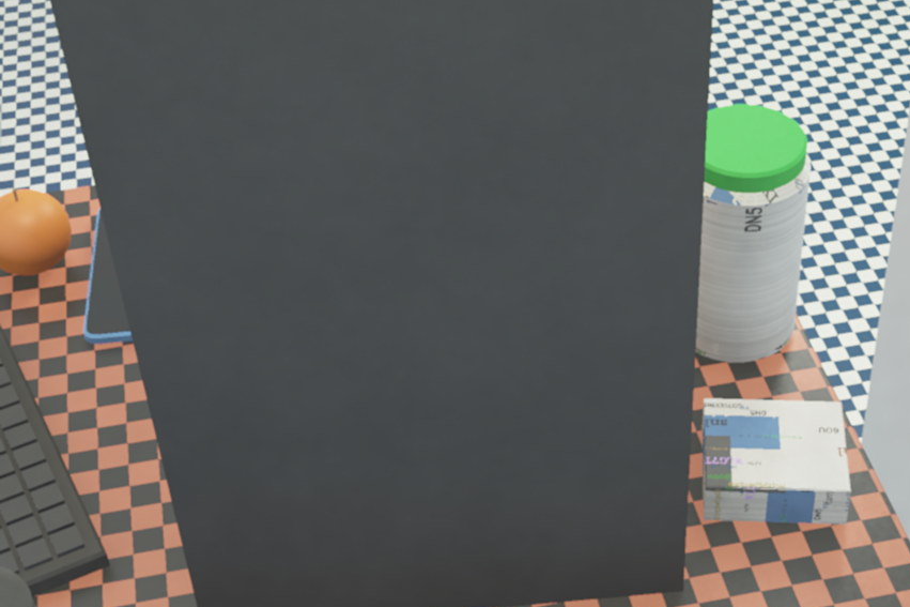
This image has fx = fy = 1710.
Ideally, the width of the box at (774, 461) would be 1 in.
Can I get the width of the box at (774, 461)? Around 3.3 in, I'd say.
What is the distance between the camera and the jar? That's 40 in.
